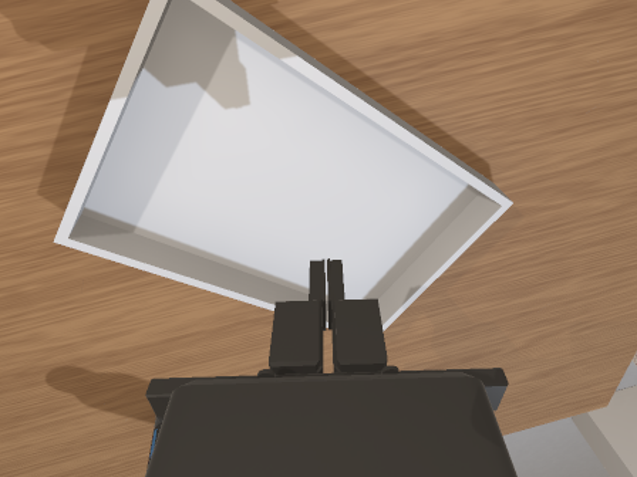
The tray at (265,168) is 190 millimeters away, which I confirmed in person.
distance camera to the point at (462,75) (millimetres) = 179
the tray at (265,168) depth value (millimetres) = 190
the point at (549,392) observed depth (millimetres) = 392
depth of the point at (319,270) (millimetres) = 133
